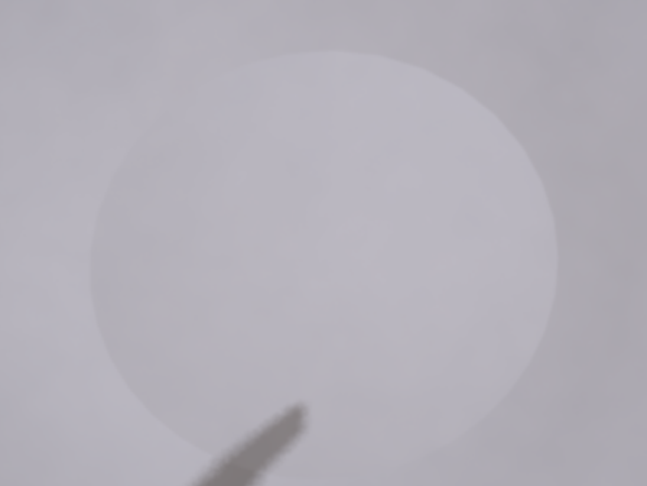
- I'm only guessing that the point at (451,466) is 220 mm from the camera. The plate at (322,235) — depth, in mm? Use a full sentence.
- Seen from the camera, the plate at (322,235) lies at a depth of 200 mm.
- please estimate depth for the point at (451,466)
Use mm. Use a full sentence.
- The point at (451,466) has a depth from the camera of 230 mm.
